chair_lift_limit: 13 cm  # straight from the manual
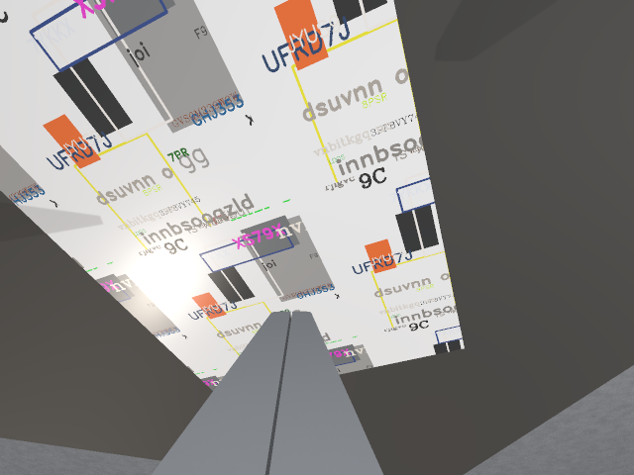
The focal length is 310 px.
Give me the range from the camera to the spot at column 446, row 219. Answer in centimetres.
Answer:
16.8
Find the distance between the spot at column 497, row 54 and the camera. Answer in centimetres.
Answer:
12.4
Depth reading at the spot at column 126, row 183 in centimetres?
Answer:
15.9
